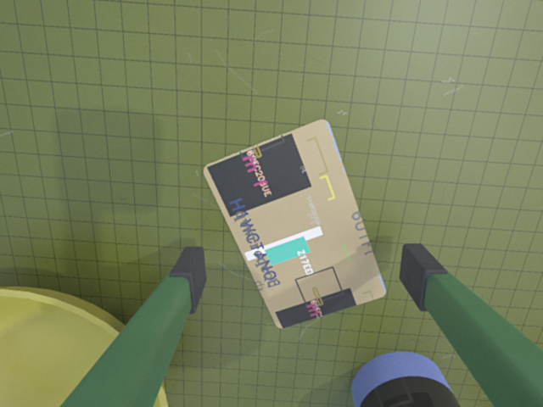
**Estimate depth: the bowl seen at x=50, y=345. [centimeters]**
16.6 cm, roughly.

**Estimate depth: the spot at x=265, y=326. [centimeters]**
16.5 cm or so.

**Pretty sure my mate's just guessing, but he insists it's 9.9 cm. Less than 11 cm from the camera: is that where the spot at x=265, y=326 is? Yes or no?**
No.

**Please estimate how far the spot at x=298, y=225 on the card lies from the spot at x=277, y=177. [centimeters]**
Straight line: 2.3 cm.

